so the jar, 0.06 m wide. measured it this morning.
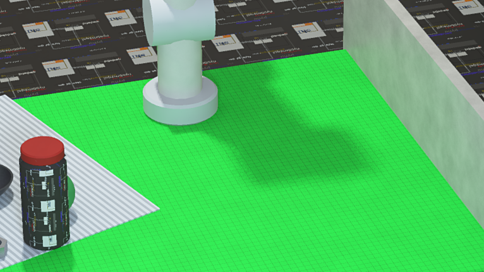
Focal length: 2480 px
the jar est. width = 0.06 m
